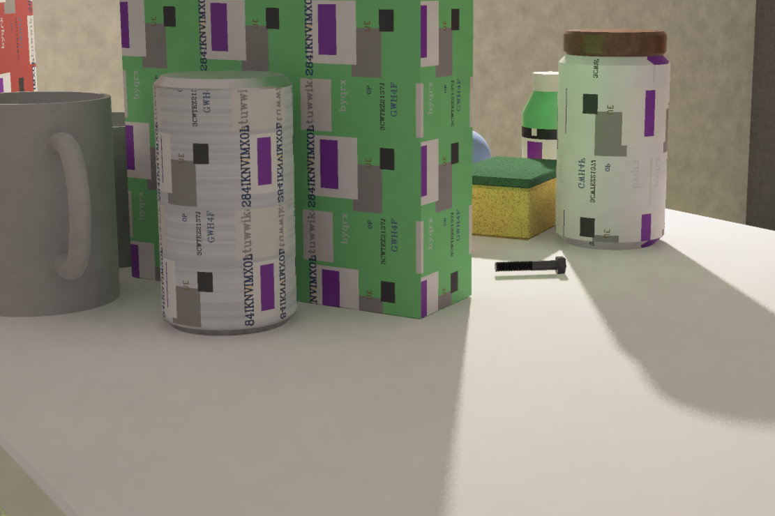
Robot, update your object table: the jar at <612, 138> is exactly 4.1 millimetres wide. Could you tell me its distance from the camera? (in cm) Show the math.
4.1 millimetres can't be right, so I'll go by the picture.
Physical span ≈ 6.9 cm
Endpoints: (557, 138), (667, 140)
Span in the image = sqrt((667 - 557)^2 + (140 - 138)^2) = 110 px
Focal length ≈ 1250 px
Distance from the camera = focal length * physical span / span in the image = 1250 * 6.9 / 110 = 78.4 cm
